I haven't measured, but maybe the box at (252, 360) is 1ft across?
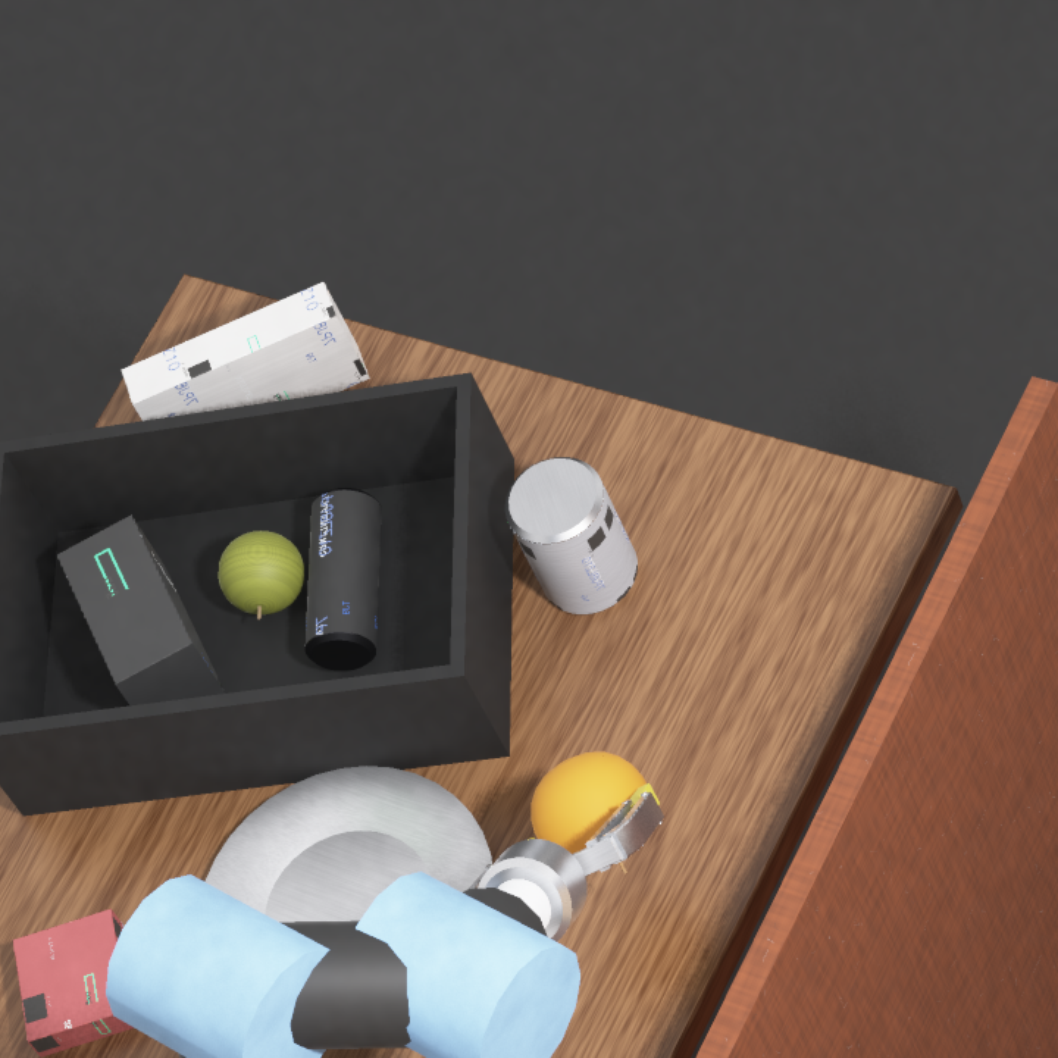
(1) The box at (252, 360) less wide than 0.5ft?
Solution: yes
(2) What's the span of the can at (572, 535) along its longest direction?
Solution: around 0.4ft
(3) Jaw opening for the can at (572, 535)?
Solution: around 0.2ft
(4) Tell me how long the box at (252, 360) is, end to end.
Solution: around 0.6ft
